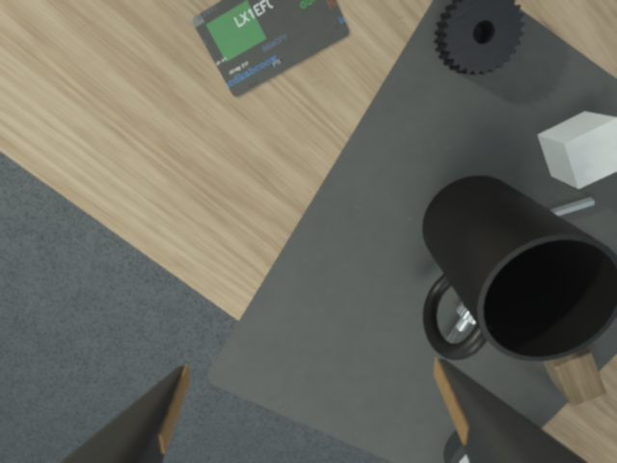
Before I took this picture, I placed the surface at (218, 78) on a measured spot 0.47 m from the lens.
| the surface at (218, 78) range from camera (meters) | 0.47 |
